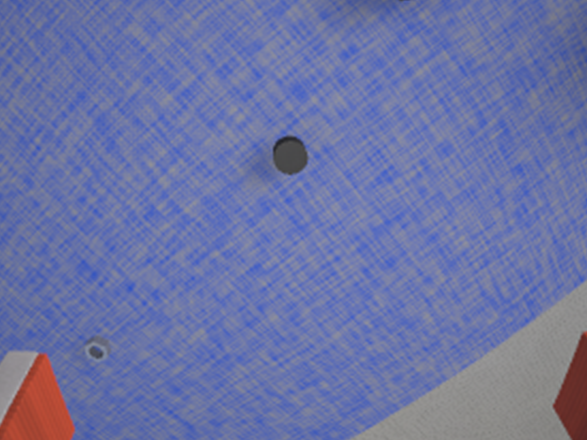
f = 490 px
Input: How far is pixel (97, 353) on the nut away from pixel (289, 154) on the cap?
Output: About 194 millimetres
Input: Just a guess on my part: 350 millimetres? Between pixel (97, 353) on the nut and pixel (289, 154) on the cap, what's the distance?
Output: About 194 millimetres
